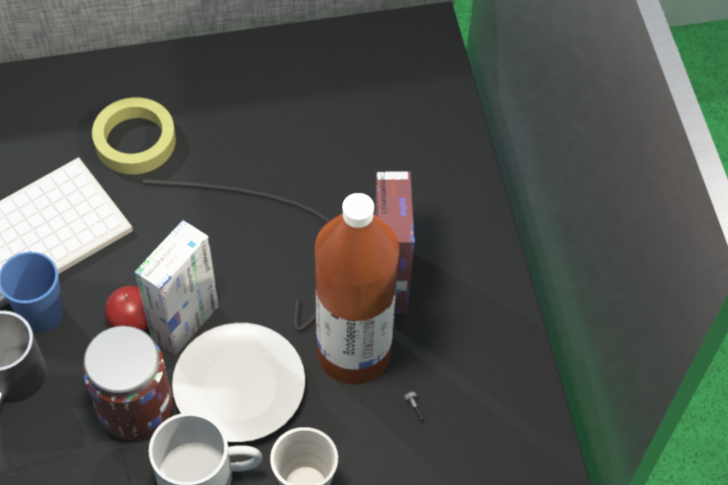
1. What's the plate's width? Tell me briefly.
Around 0.5 feet across.
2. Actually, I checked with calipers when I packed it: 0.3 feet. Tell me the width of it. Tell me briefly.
Based on your figure, 0.3 feet.
